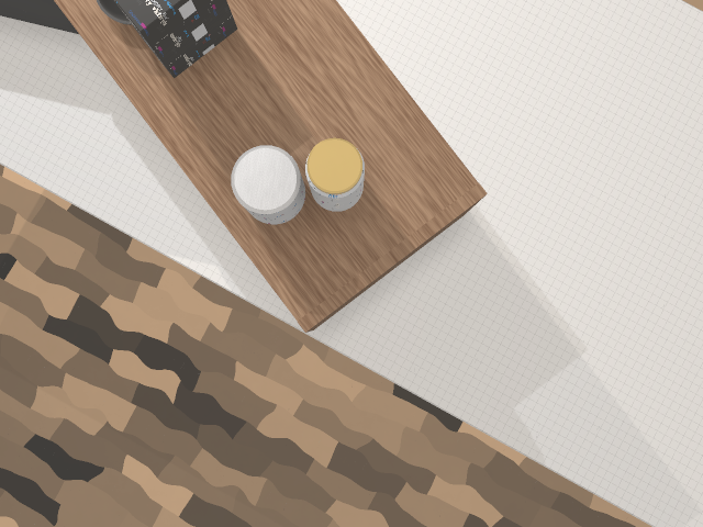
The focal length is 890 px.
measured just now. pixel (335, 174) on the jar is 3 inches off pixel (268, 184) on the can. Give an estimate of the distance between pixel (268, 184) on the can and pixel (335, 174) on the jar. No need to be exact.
You said it's 3 inches.
